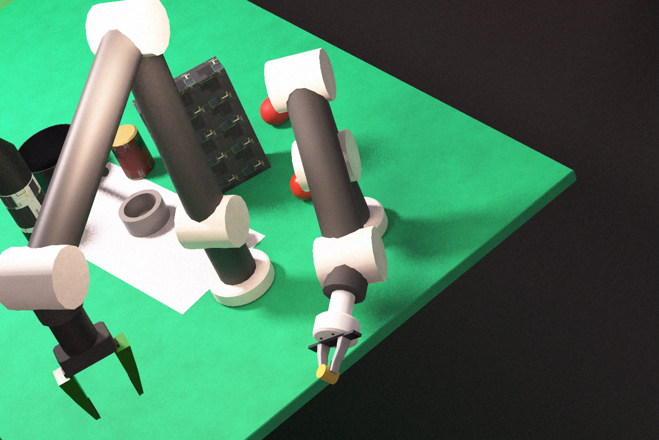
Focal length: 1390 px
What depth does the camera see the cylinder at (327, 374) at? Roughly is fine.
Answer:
8ft
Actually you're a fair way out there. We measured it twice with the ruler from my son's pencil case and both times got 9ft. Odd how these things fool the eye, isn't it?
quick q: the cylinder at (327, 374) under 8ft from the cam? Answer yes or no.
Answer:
No
